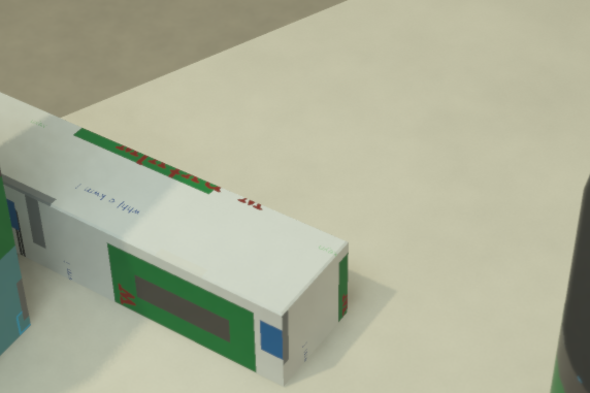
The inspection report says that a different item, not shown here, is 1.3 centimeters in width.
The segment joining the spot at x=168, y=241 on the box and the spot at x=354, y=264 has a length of 8.5 centimeters.
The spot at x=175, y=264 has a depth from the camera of 49.5 centimeters.
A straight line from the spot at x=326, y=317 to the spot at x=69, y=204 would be 10.8 centimeters long.
